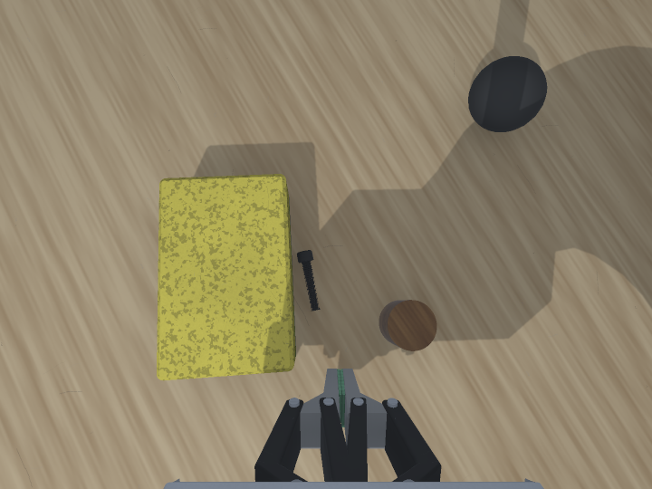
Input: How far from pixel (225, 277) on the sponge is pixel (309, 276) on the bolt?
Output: 0.051 m
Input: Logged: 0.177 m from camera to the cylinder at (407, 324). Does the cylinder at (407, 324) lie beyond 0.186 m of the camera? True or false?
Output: false
